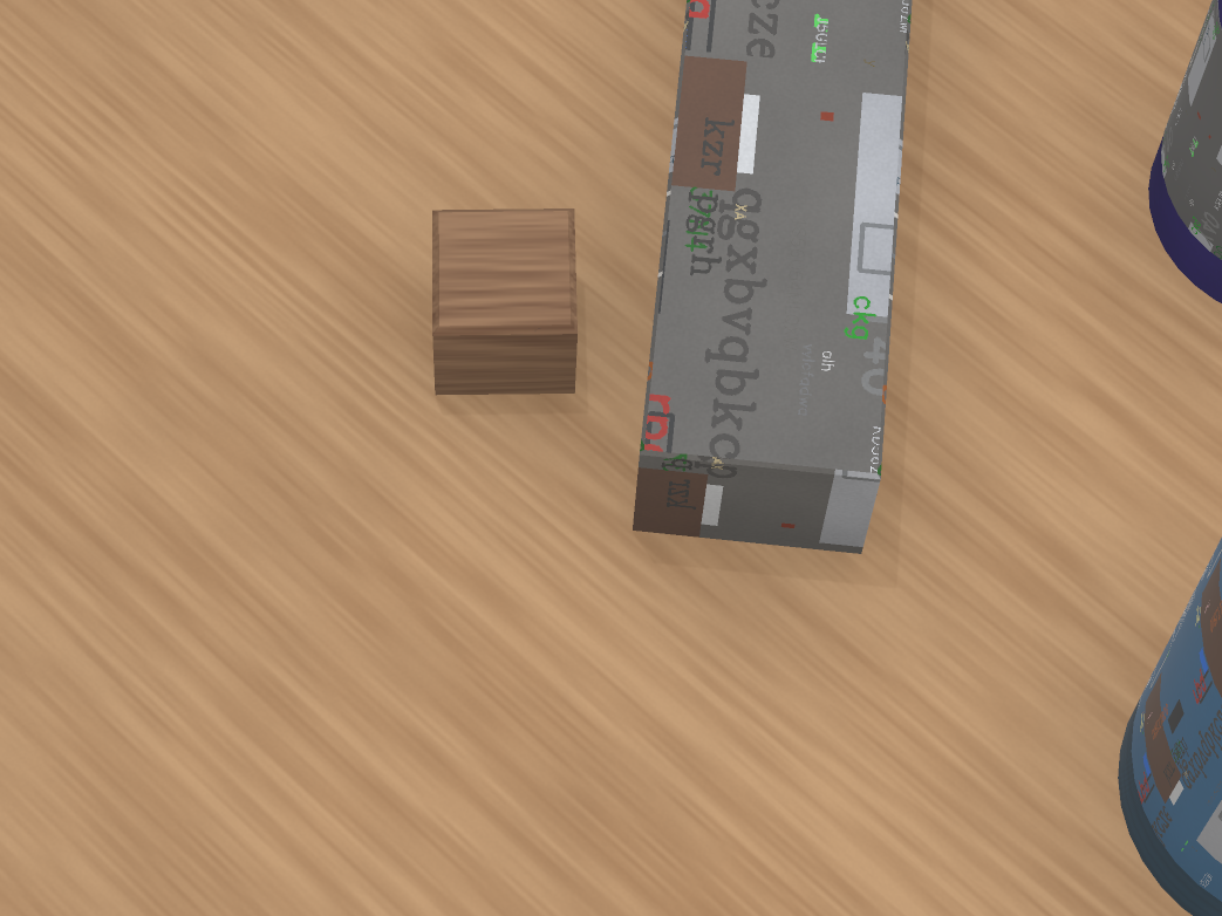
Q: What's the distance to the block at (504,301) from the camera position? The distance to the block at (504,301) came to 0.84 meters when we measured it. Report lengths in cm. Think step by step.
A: Distance ≈ 84.0 cm, as given
There's nothing to calculate: the depth is 84.0 cm.
